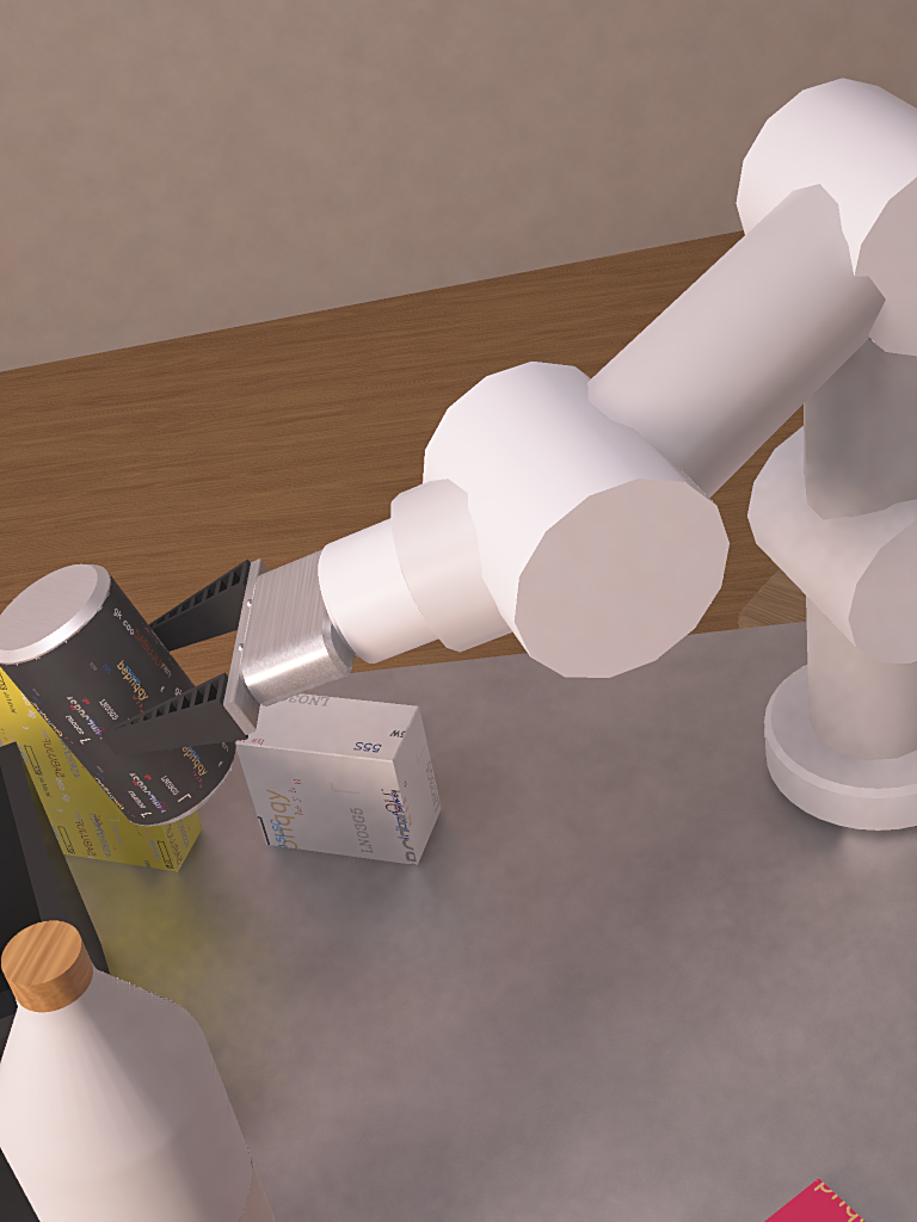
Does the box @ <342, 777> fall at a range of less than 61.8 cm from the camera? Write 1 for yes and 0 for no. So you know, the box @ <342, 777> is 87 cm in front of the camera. 0
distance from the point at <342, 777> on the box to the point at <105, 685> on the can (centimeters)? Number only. 21.7
